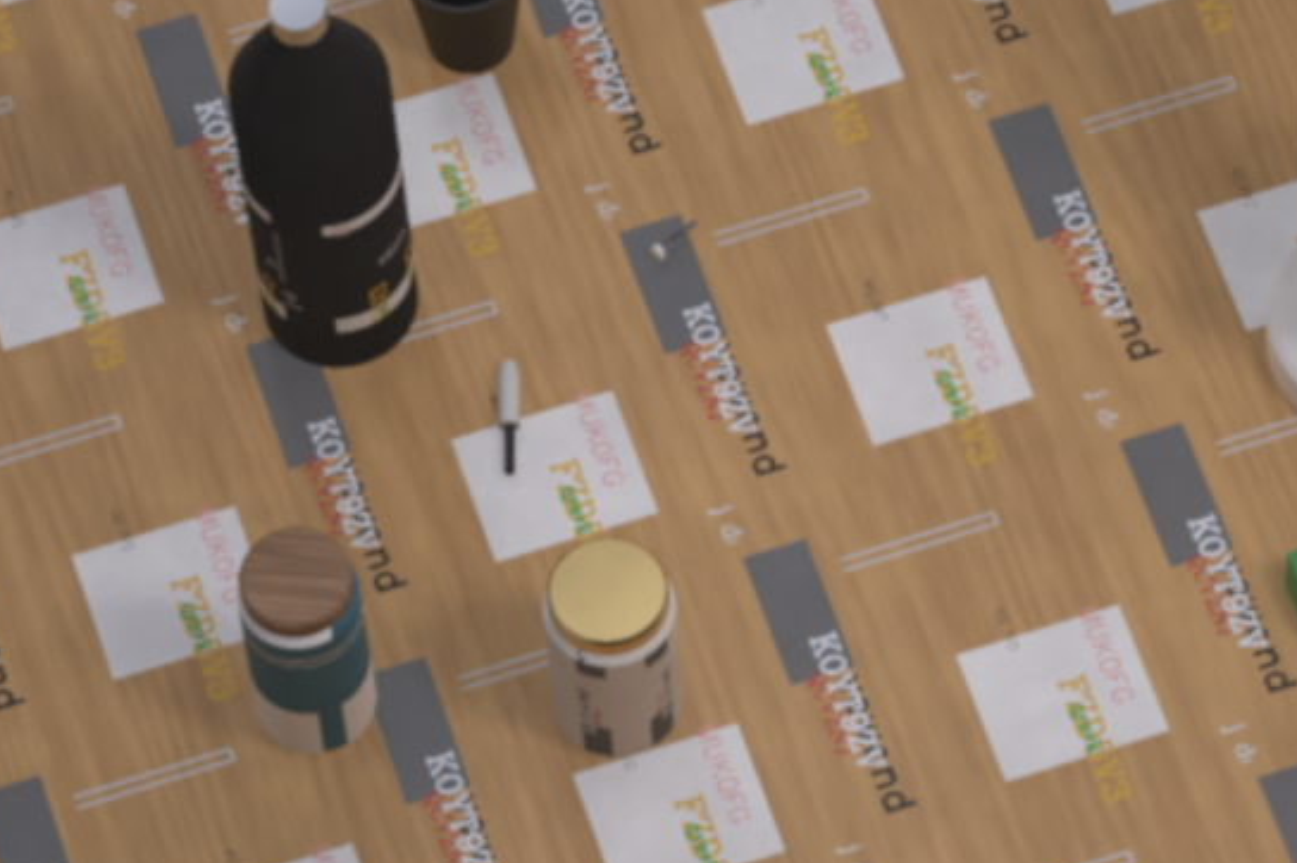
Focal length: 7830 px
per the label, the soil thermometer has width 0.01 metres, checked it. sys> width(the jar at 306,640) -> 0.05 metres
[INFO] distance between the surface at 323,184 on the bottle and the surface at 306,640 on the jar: 0.19 metres
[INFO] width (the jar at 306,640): 0.05 metres
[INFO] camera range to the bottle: 3.24 metres
